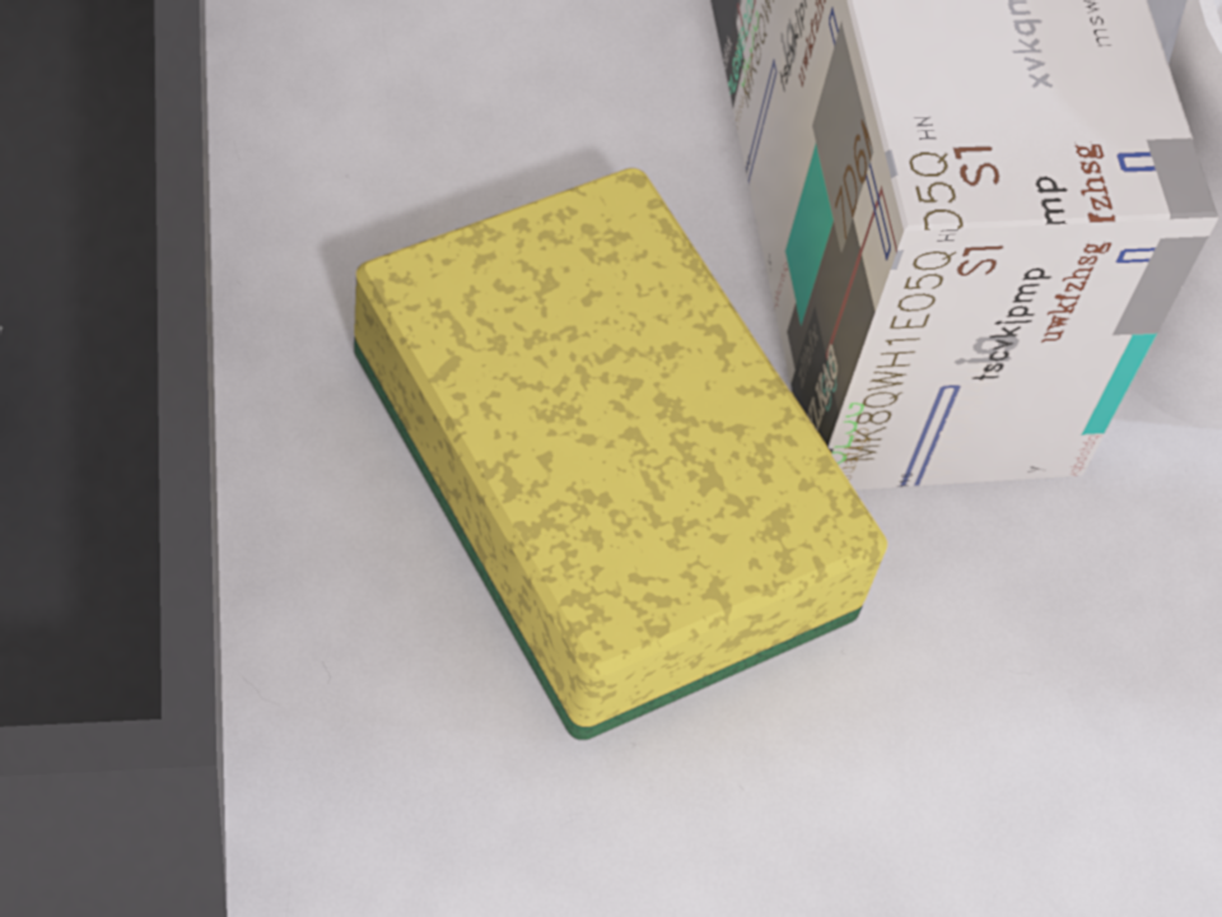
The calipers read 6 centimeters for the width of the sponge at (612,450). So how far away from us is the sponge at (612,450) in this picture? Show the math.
True span = 6.0 cm (your figure)
Edges: (454, 529), (764, 354)
Apparent span = sqrt((764 - 454)^2 + (529 - 354)^2) = 356 px
Focal length ≈ 2410 px
Depth = focal length * true span / apparent span = 2410 * 6.0 / 356 = 40.6 cm
